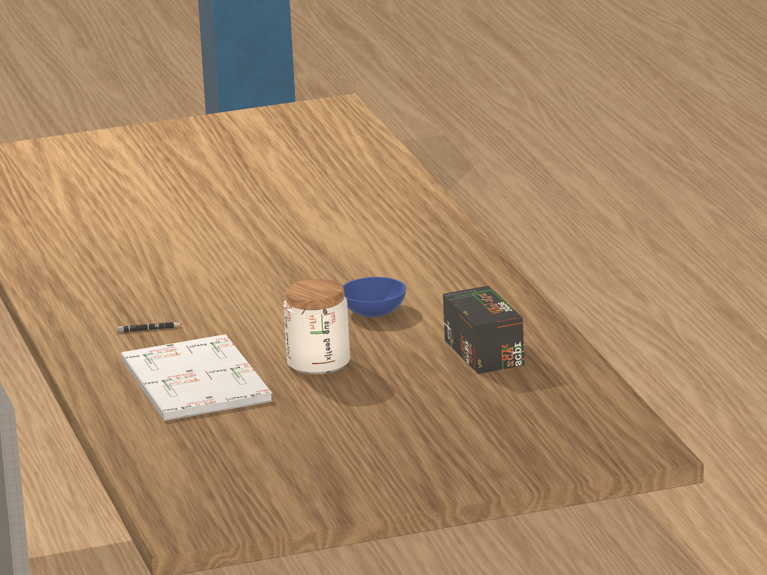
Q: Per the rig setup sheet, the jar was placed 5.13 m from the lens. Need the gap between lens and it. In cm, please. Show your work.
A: Distance ~ 513.0 cm (as stated)
Answer: 513.0 cm
